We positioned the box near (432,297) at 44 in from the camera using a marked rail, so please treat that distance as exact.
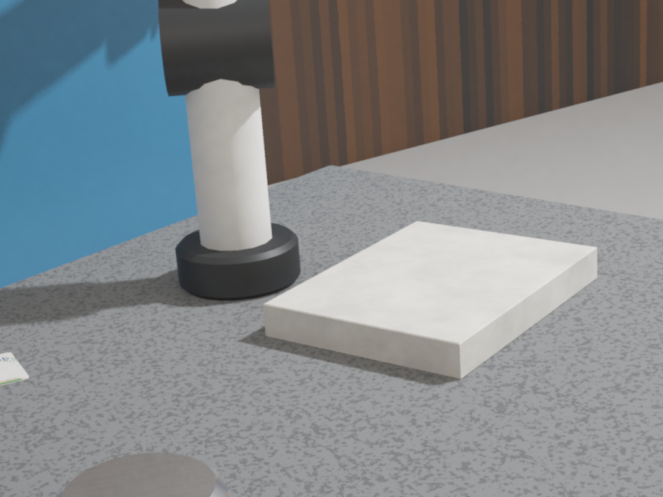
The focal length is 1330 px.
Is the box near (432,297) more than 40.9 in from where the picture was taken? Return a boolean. true
